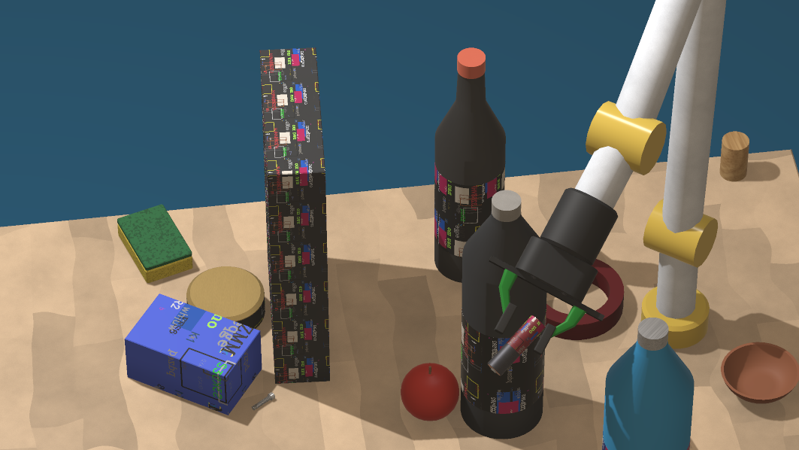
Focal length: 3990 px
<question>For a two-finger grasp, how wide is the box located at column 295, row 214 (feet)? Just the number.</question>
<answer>0.2</answer>
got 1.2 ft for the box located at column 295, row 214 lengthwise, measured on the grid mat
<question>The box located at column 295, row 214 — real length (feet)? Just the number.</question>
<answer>1.2</answer>
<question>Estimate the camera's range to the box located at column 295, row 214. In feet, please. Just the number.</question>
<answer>13.6</answer>
